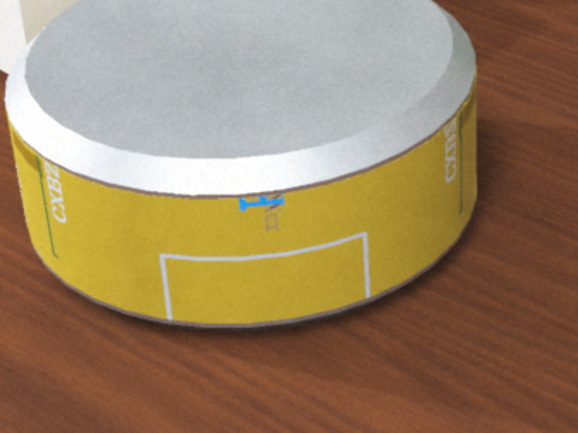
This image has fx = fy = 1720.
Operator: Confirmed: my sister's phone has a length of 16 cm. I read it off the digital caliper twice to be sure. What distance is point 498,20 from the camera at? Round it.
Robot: 39 cm.
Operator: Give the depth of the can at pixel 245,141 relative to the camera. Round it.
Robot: 28 cm.
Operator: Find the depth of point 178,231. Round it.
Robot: 28 cm.
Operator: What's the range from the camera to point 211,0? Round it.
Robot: 33 cm.
